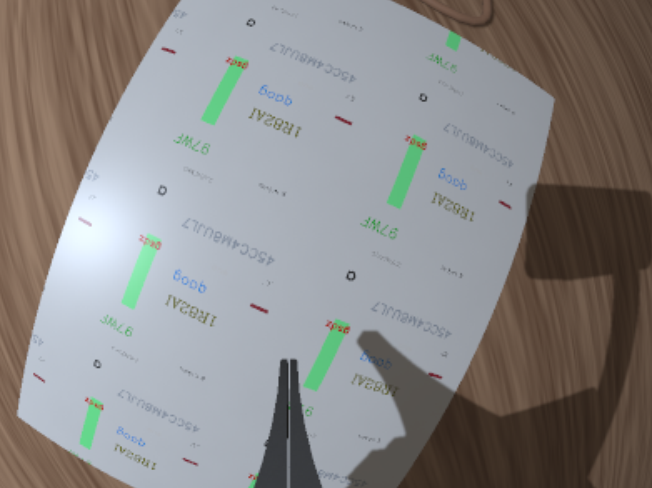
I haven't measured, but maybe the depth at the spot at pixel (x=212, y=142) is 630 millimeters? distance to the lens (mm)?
150
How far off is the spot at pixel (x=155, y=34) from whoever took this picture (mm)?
144
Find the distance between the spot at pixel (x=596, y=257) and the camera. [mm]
179
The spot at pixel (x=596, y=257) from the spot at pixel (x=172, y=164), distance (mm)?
239
